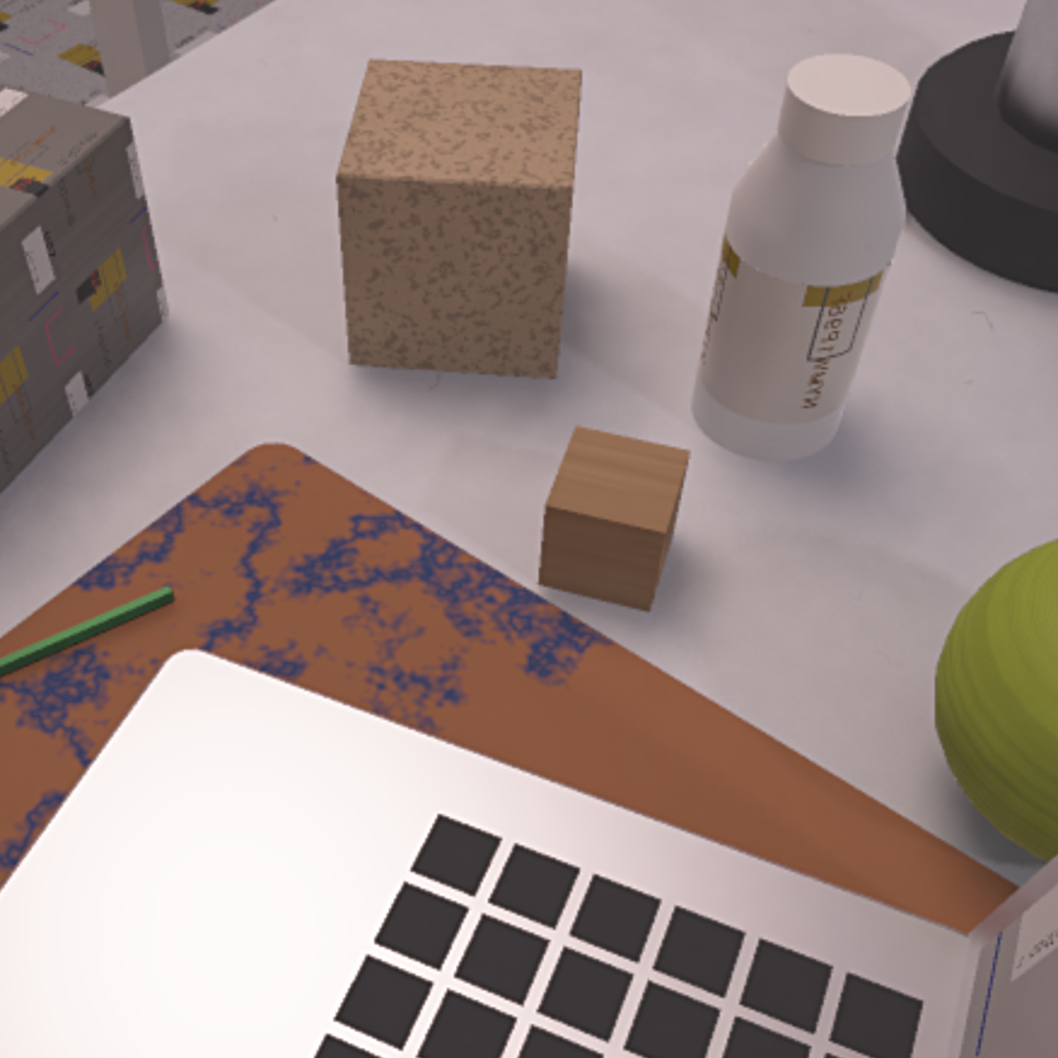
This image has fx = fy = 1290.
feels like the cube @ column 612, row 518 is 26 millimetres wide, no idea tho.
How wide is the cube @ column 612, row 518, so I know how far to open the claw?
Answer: 33 millimetres
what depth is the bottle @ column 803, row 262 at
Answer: 336 millimetres
